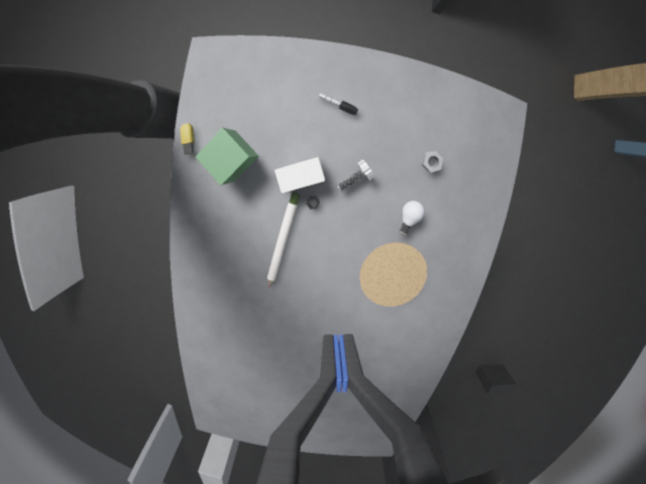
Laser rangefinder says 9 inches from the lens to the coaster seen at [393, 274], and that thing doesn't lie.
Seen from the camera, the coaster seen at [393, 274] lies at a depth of 9 inches.
